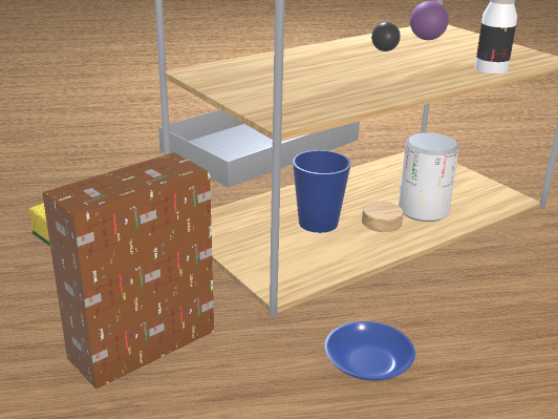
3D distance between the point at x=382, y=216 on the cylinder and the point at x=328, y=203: 83 millimetres.
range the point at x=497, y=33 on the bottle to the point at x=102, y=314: 594 millimetres.
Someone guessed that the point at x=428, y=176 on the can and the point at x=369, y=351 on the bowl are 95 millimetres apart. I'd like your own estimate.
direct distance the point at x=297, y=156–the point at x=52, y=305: 378 millimetres.
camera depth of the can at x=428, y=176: 1014 millimetres.
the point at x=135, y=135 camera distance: 1330 millimetres.
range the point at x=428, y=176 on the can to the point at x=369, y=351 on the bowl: 314 millimetres.
